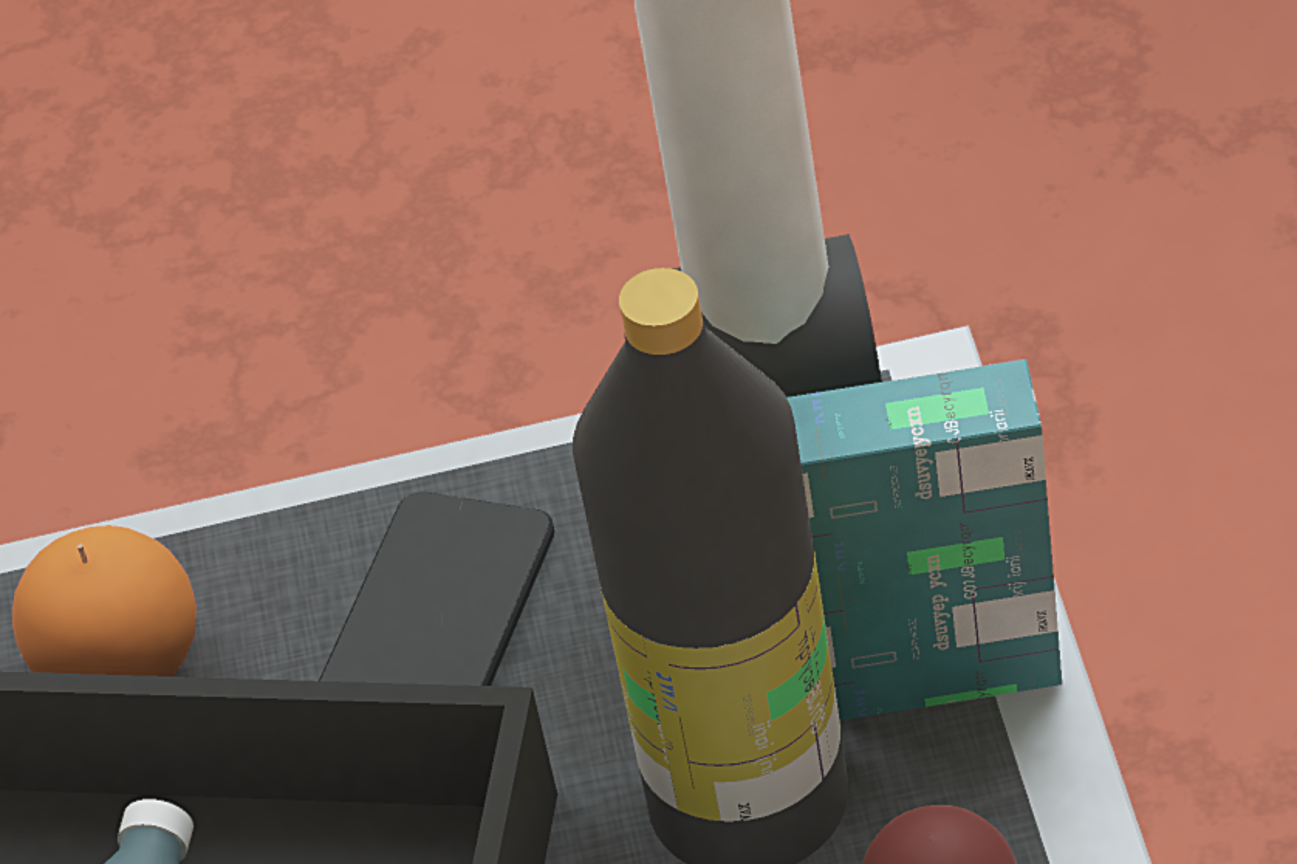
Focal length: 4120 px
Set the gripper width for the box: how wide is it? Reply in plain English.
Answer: Roughly 10 cm.
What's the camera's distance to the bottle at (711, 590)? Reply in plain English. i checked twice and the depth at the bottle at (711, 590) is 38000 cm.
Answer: Roughly 162 cm. The 38000 cm figure must have the wrong number or unit.
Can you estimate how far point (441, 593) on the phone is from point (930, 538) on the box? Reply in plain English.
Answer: ~26 cm
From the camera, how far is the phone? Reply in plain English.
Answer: It's roughly 187 cm from the lens.
